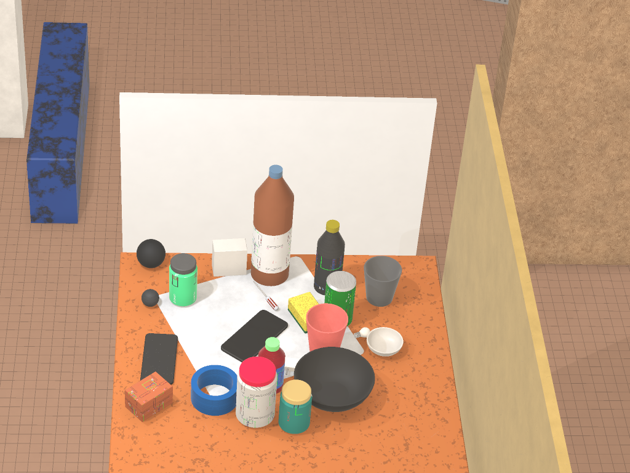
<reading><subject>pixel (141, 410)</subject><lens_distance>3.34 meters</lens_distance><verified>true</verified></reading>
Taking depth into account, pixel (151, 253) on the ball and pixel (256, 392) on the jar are 0.52 meters apart.
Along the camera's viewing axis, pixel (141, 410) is 3.34 meters out.
